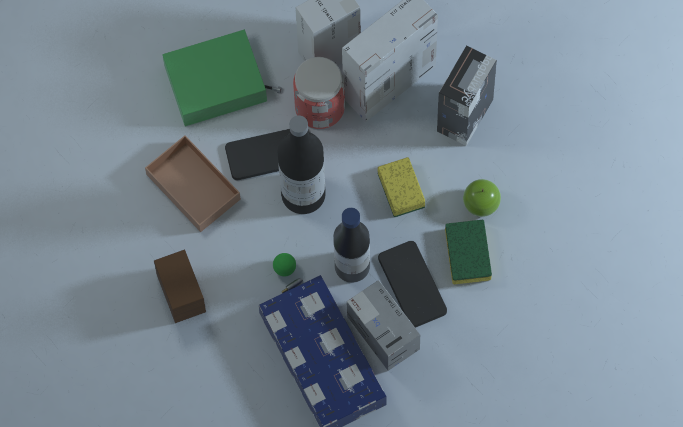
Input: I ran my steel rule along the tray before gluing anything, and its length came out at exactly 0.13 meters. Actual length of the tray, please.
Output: 0.13 meters
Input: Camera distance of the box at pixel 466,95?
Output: Approximately 3.99 meters
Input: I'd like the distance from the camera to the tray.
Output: Approximately 4.09 meters
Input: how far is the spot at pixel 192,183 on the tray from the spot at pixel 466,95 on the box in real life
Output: Approximately 0.42 meters
